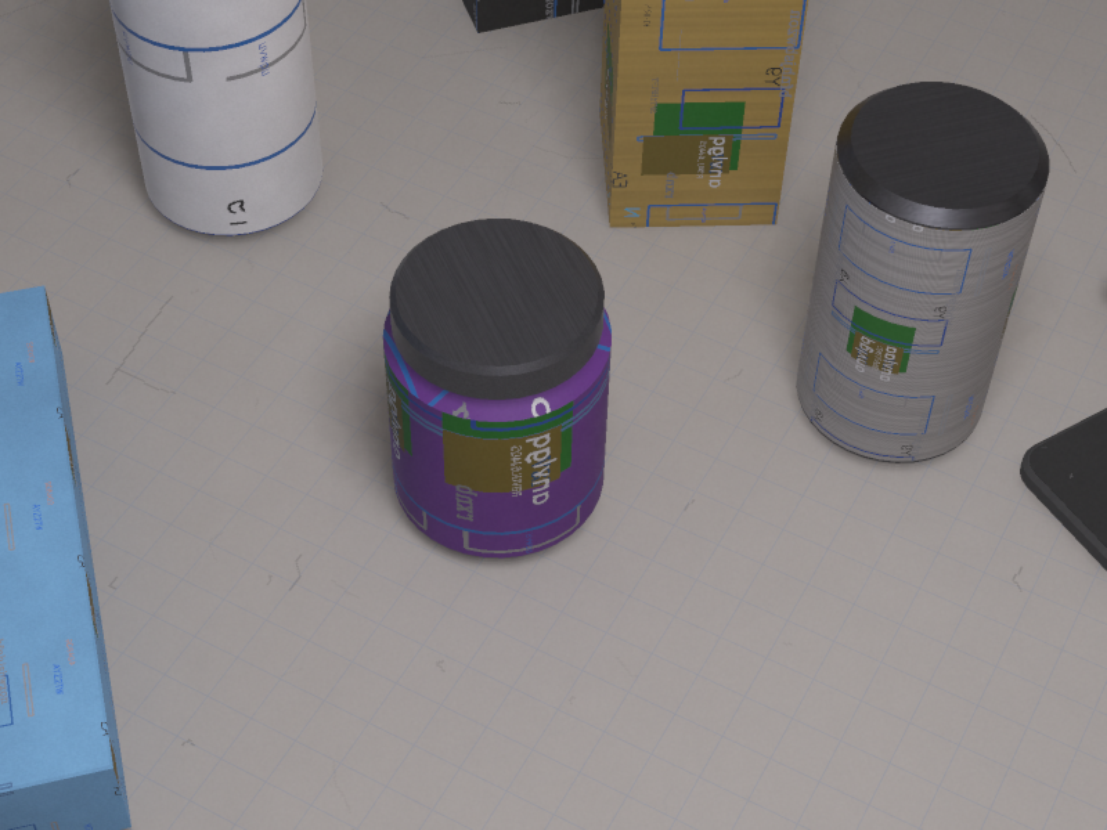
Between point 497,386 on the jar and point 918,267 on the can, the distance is 136 mm.
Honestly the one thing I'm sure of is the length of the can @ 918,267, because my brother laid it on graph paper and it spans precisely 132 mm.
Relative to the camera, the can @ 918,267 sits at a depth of 616 mm.
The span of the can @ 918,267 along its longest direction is 132 mm.
